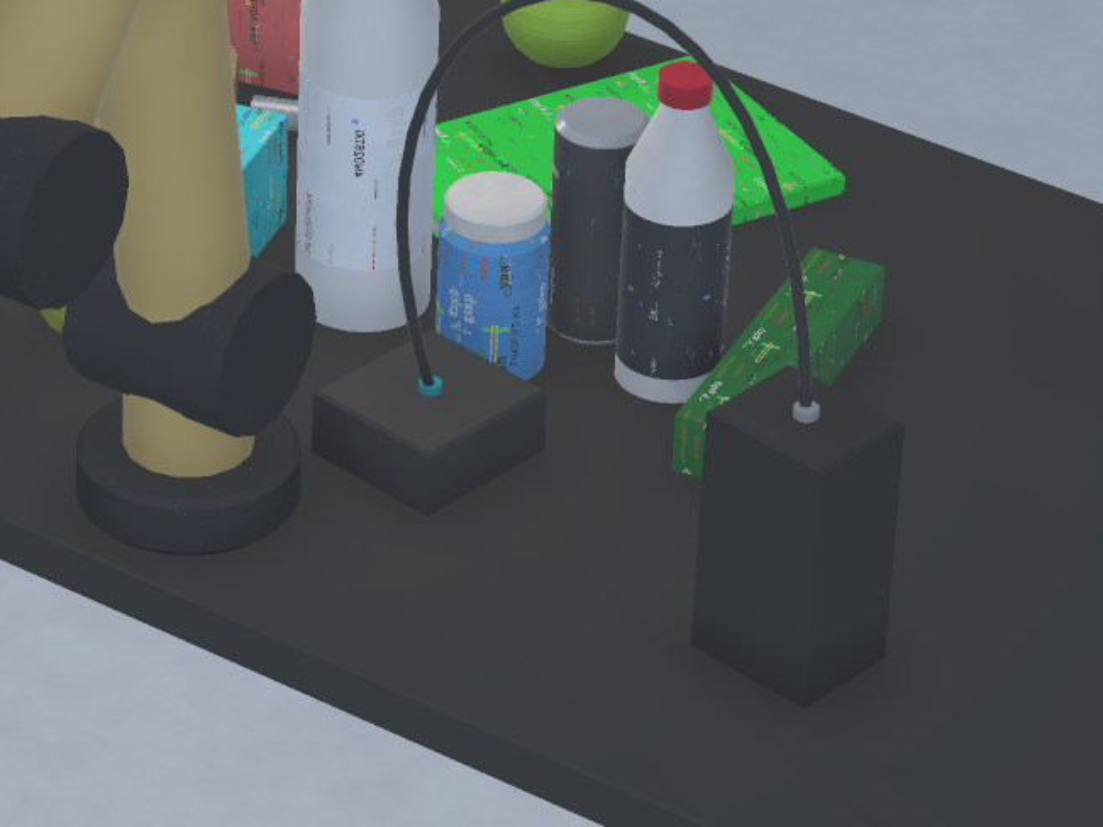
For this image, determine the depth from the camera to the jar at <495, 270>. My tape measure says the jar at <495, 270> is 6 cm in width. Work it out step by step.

Actual size = 6.0 cm (as stated)
Edge pixels: (437, 272), (547, 277)
Apparent size = √((547 - 437)² + (277 - 272)²) = 110 px
Focal length ≈ 5670 px
Distance from the camera = focal length × actual size / apparent size = 5670 × 6.0 / 110 = 309.3 cm
